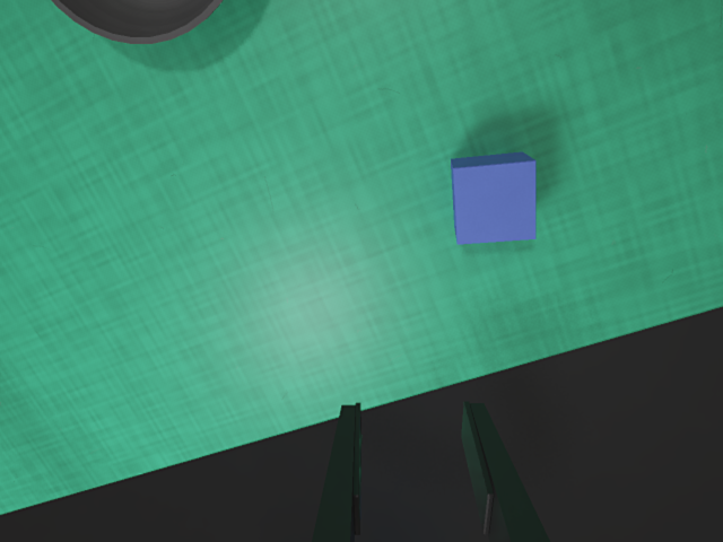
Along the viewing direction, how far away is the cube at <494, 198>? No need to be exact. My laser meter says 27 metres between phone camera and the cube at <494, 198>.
Roughly 0.23 metres. The 27 metres figure must have the wrong number or unit.
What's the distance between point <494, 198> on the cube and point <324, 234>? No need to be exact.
0.1 metres.
